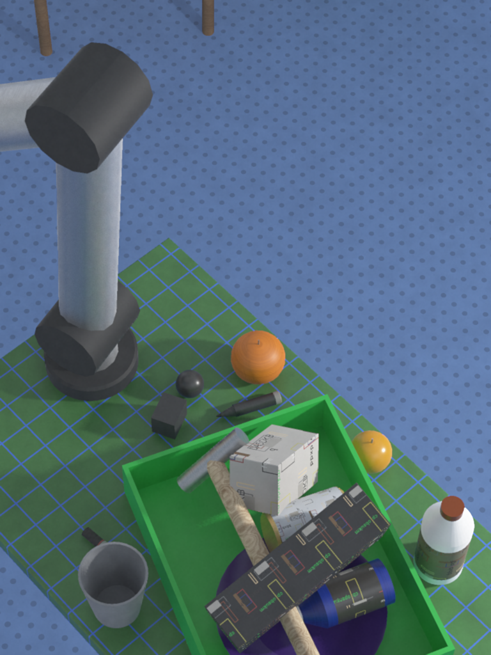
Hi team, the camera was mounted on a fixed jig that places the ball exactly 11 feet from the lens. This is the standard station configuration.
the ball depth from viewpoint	11 feet
